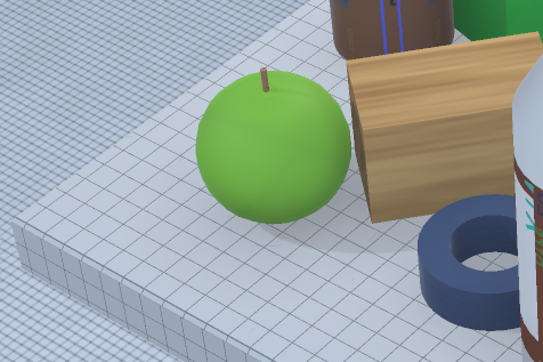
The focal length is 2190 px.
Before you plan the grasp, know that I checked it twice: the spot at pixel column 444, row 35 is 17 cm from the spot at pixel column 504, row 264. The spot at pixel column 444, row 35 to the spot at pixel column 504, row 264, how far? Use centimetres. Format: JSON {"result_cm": 17}
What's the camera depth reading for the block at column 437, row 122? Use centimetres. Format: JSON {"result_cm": 105.1}
